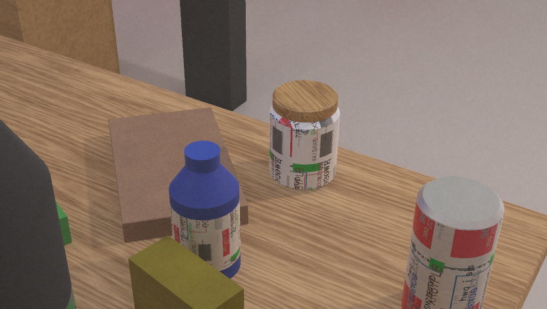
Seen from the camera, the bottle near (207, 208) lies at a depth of 0.61 meters.
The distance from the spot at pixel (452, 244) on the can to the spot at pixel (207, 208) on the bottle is 0.2 meters.
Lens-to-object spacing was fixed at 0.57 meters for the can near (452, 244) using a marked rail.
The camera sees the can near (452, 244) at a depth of 0.57 meters.
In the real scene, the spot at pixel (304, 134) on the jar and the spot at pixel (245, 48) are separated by 1.49 meters, point to point.
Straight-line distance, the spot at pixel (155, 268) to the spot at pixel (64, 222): 0.15 meters.
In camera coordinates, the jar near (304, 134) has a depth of 0.76 meters.
